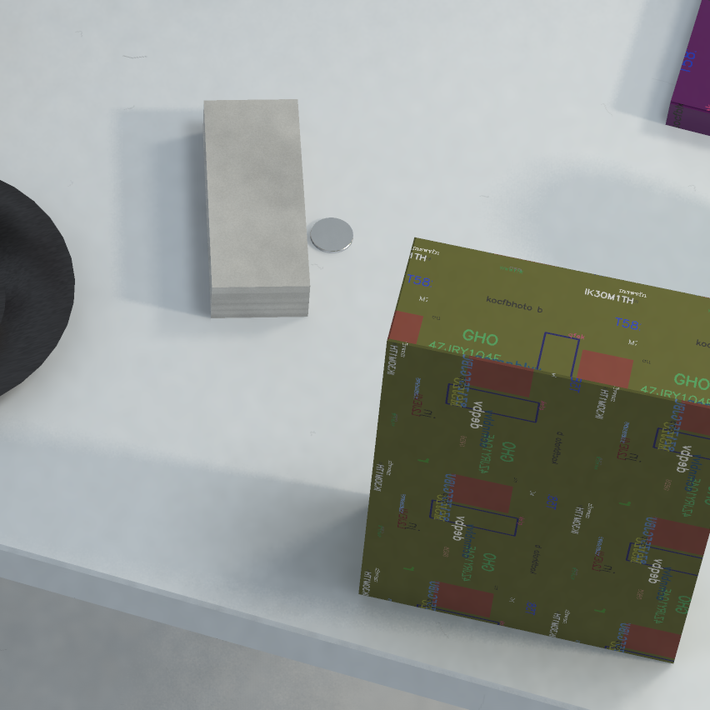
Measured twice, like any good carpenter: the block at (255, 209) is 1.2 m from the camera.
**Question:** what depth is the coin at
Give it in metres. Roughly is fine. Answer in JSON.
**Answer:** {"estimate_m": 1.2}

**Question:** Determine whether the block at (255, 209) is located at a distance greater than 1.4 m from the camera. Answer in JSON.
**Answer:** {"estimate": false}

